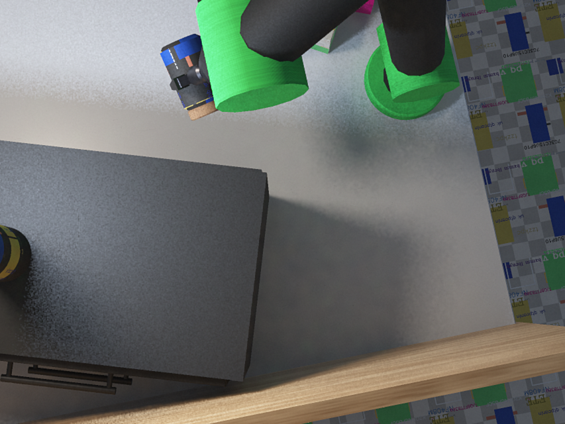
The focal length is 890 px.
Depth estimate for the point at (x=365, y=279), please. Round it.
I'd say 1.5 m.

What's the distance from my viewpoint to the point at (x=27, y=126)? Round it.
1.5 m.

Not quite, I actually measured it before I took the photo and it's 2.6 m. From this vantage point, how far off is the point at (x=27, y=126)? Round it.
That's 2.6 m.

